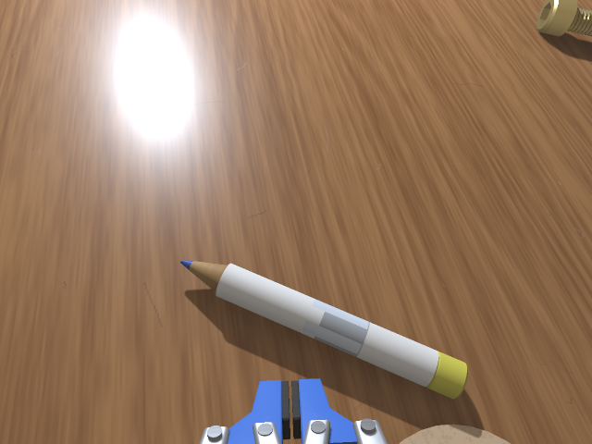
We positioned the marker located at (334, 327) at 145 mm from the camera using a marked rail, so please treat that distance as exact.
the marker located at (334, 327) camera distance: 145 mm.
